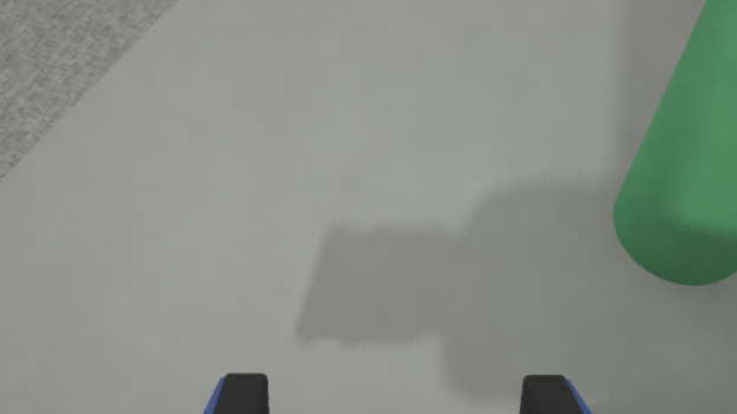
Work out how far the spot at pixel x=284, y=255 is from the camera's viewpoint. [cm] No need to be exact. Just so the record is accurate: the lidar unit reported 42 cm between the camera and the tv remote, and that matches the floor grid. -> 22 cm
